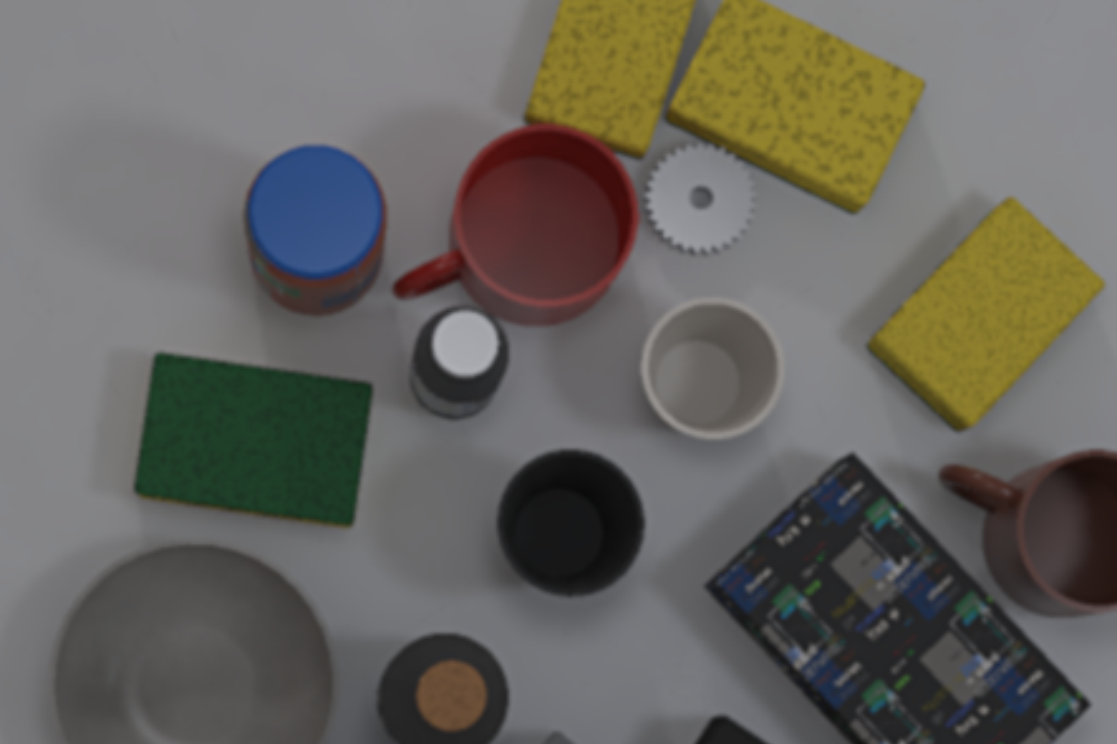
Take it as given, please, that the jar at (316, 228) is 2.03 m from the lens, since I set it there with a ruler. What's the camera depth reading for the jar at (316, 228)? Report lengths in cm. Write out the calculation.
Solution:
Distance = 203.0 cm (as stated)
There's nothing to calculate: the depth is 203.0 cm.
